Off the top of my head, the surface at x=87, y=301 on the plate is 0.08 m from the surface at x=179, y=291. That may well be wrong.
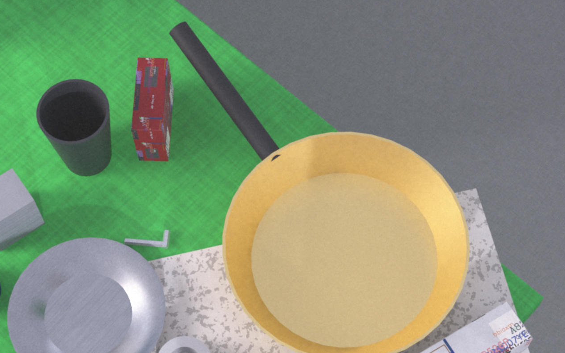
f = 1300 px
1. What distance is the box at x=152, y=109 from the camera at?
1.29 m
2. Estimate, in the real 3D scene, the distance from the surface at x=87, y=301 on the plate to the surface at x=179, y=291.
0.09 m
